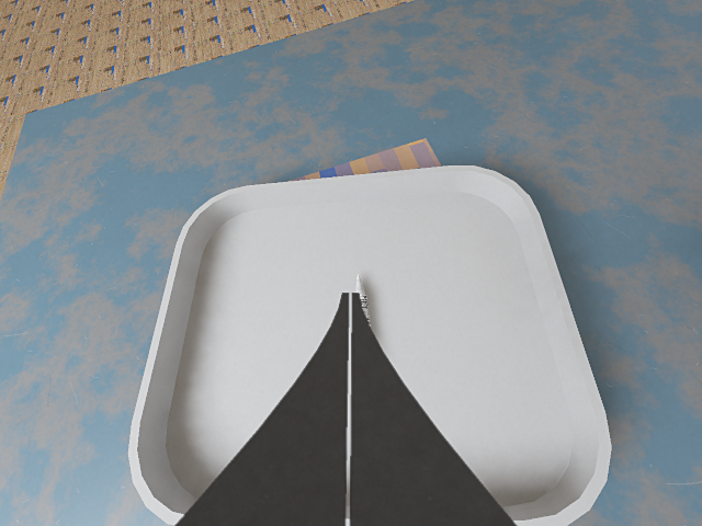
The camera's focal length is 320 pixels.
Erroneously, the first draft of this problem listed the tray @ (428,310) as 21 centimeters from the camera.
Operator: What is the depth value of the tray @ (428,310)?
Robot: Depth: 26.6 centimeters.
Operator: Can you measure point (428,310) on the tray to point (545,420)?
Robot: I get 10.9 centimeters.
